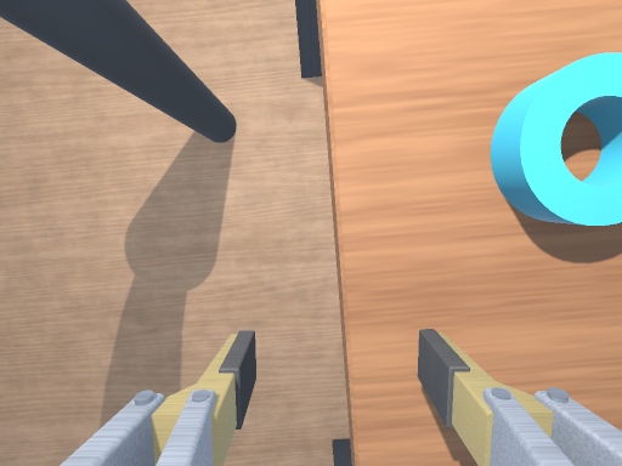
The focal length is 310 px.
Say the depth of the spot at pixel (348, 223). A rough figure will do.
14 cm.

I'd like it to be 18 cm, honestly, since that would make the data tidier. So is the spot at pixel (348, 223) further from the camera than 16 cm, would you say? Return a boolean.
False

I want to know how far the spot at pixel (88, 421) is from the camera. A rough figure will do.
92 cm.

